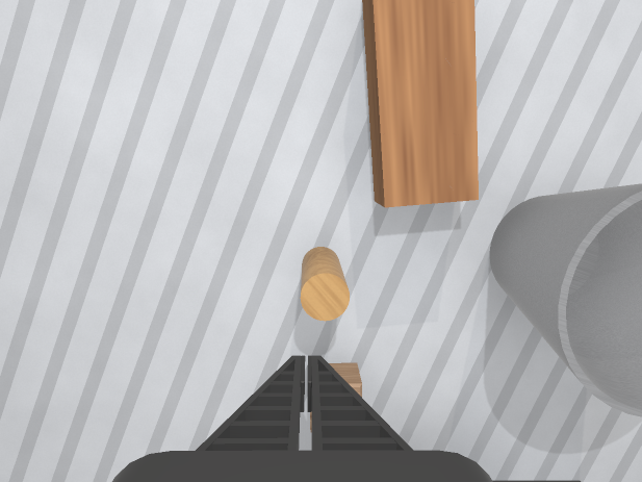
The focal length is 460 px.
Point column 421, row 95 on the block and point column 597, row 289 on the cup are 5.8 inches apart.
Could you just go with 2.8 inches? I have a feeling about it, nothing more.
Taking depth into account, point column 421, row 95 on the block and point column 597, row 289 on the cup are 5.8 inches apart.
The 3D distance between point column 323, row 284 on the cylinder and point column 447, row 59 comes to 4.6 inches.
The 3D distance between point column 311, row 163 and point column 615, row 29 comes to 7 inches.
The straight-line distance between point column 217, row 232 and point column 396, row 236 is 3.9 inches.
